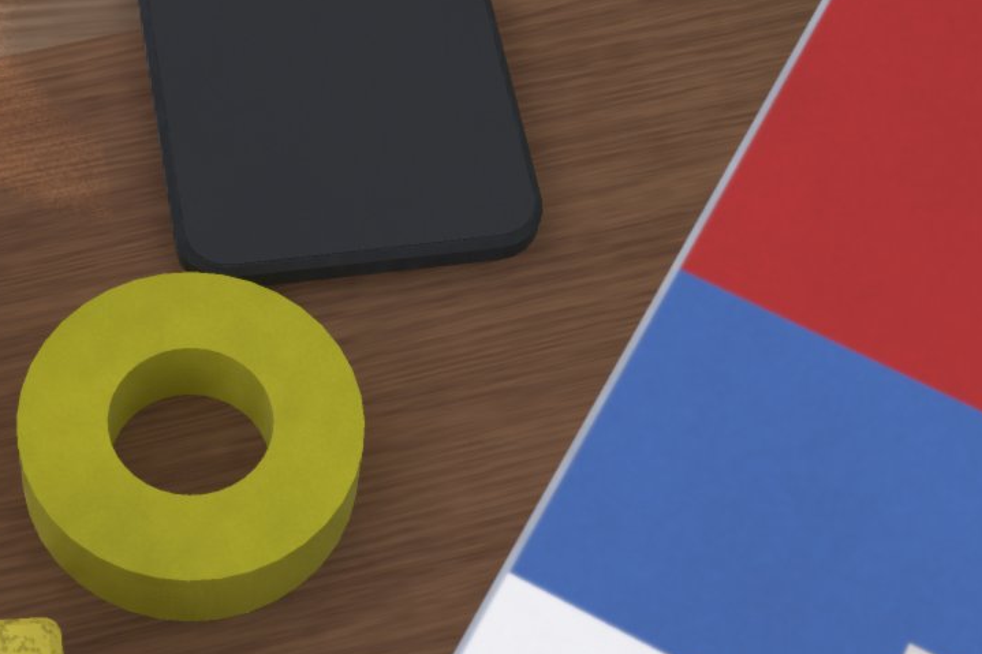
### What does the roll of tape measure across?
The width across the roll of tape works out to 66 millimeters.

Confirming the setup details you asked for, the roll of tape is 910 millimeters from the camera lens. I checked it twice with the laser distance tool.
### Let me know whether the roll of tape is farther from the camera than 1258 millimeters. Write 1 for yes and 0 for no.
0

